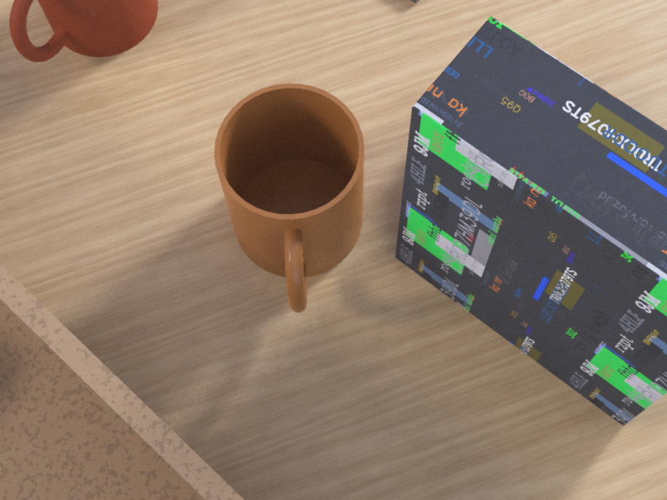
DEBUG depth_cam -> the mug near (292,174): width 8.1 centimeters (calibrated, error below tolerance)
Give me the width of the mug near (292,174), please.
8.1 centimeters

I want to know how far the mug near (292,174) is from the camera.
Approx. 68.4 centimeters

